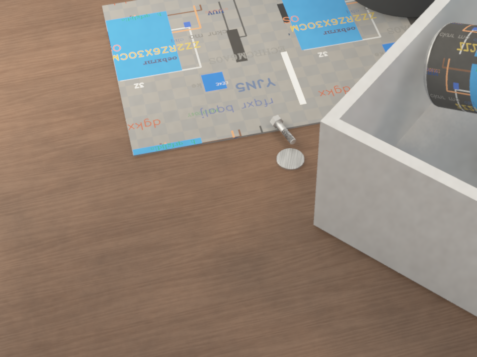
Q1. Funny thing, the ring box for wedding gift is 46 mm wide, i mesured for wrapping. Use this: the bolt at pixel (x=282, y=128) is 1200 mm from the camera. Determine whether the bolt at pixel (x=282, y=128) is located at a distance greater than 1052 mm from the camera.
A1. Yes

